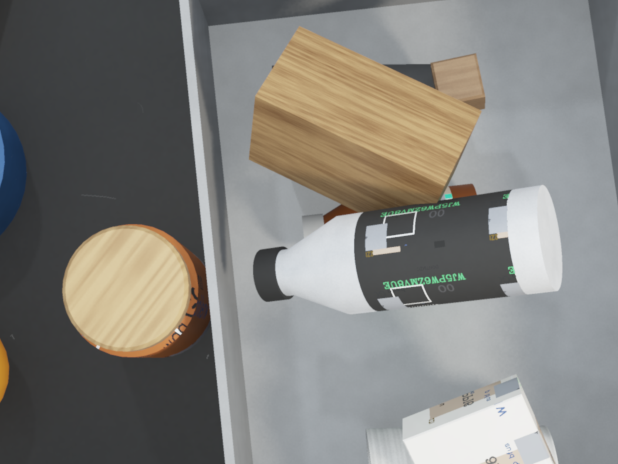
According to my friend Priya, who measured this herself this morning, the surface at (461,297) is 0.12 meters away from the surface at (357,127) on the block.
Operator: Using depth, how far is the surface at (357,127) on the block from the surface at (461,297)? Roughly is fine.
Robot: 0.12 meters
